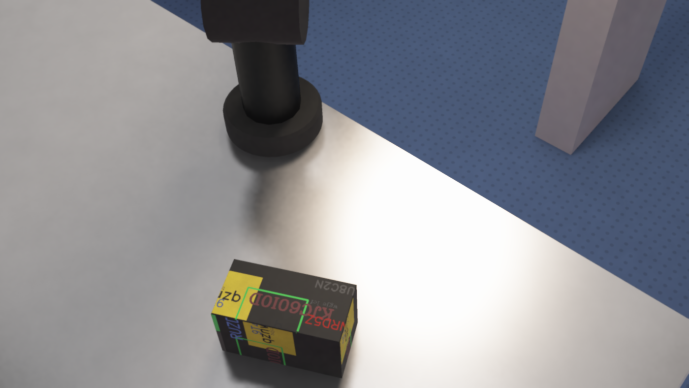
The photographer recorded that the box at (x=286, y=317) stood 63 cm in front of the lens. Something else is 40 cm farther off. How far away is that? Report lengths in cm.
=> 103
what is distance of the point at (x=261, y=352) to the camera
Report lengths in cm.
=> 66.7
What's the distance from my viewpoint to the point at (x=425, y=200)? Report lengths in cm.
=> 78.6
